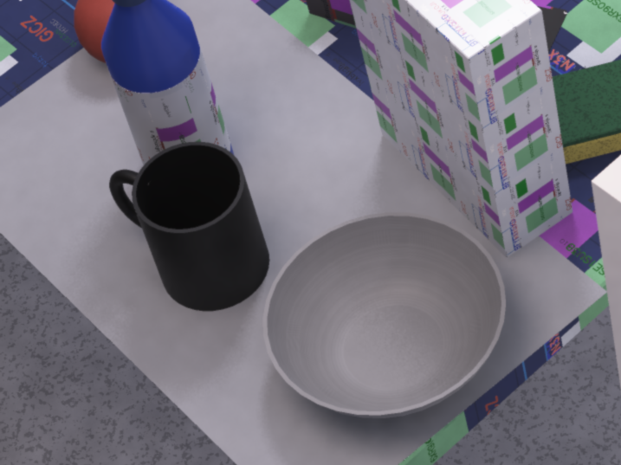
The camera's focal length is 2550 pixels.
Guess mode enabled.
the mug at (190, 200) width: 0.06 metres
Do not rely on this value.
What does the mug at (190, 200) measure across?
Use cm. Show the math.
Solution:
Depth ≈ 177.6 cm
Opposite edges: (150, 249), (253, 203)
Span in pixels = sqrt((253 - 150)^2 + (249 - 203)^2) = 113 px
True span = depth * span in pixels / focal length = 177.6 * 113 / 2550 = 7.9 cm
